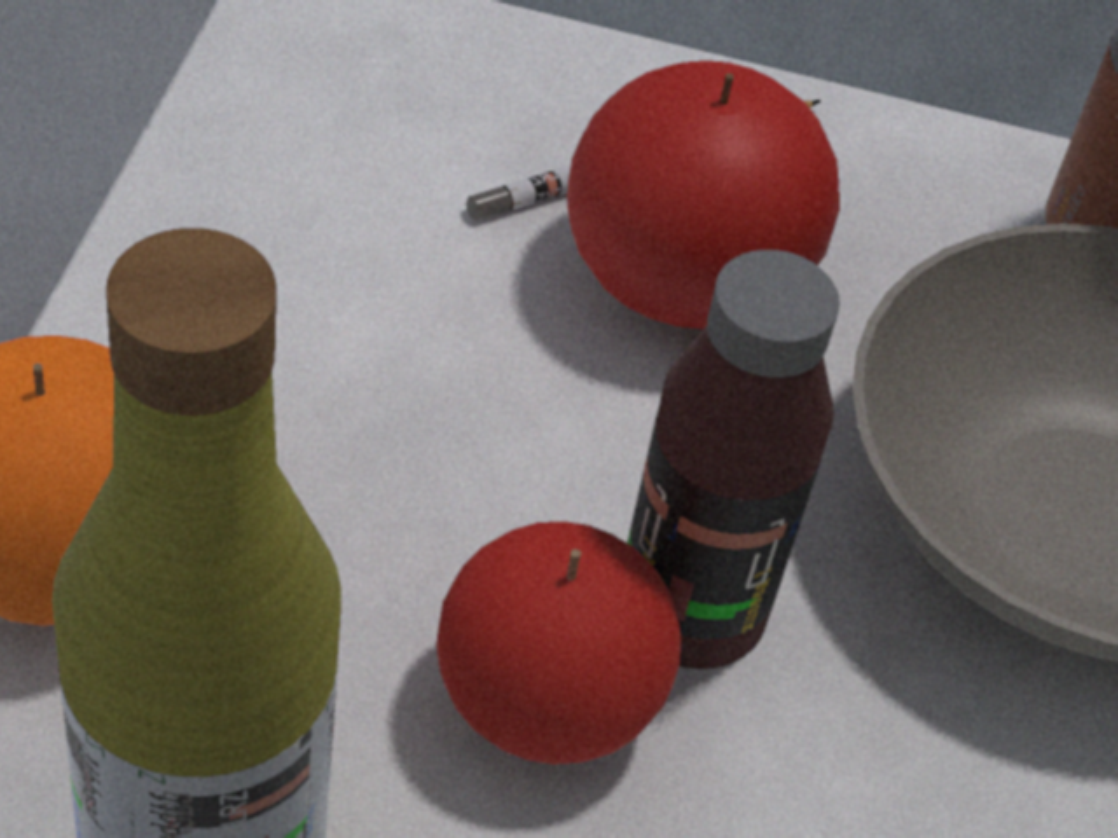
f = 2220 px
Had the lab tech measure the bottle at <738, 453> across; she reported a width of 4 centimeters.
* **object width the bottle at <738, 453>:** 4 centimeters.
